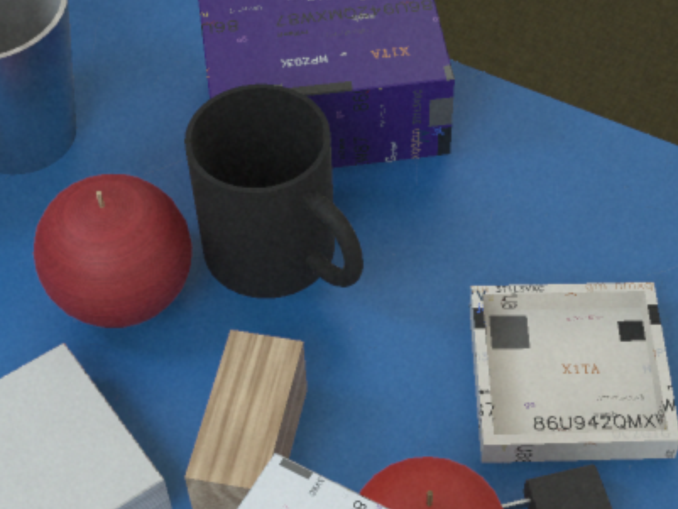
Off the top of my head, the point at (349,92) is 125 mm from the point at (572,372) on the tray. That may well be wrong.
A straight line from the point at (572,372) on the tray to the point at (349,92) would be 193 mm long.
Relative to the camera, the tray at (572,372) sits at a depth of 717 mm.
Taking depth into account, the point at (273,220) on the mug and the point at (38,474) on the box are 166 mm apart.
